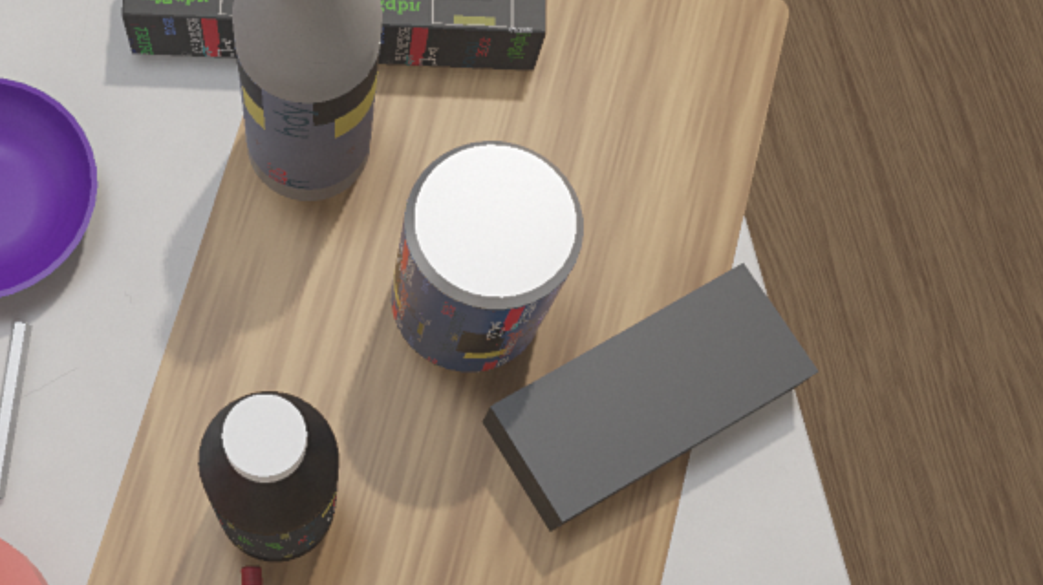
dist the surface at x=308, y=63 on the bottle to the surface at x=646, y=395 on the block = 8.5 in
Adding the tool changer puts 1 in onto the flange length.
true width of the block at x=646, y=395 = 2.4 in
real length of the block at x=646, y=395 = 5.6 in
